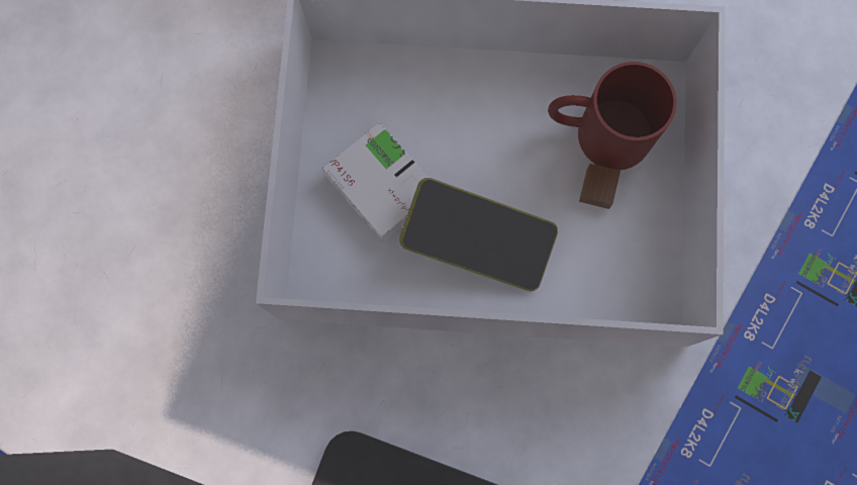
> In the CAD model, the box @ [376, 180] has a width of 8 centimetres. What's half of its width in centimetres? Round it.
4 centimetres
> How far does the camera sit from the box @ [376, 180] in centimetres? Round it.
98 centimetres
